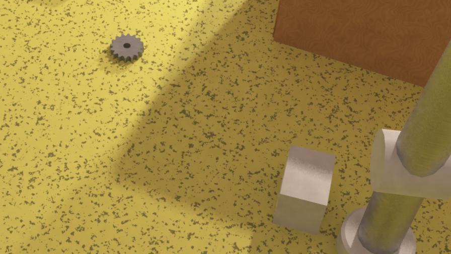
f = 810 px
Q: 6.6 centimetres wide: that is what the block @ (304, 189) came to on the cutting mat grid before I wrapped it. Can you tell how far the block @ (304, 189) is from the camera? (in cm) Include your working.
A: Physical span ~ 6.6 cm (given)
Edges: (281, 184), (328, 195)
Span in pixels = sqrt((328 - 281)**2 + (195 - 184)**2) = 48 px
Distance = focal length * physical span / span in pixels = 810 * 6.6 / 48 = 111.4 cm
